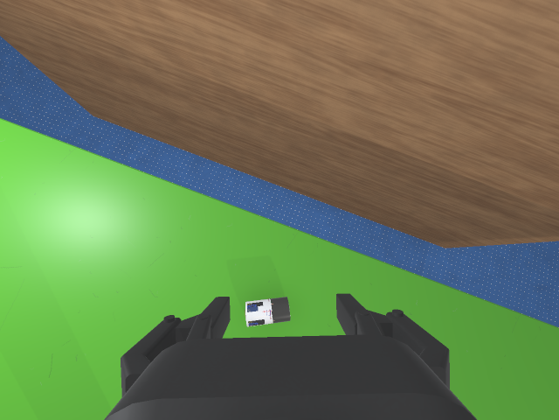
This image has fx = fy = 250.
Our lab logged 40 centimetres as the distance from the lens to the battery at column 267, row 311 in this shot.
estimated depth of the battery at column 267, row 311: 40 centimetres
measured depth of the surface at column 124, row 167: 46.7 centimetres
